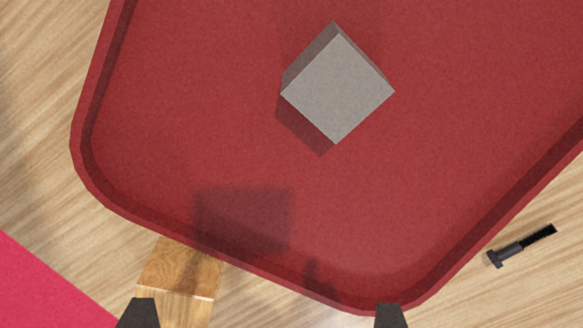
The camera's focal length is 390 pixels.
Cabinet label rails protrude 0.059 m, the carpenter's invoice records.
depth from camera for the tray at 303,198 ~0.269 m
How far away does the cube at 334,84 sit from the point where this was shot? ~0.191 m
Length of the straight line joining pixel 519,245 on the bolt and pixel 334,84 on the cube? ~0.19 m
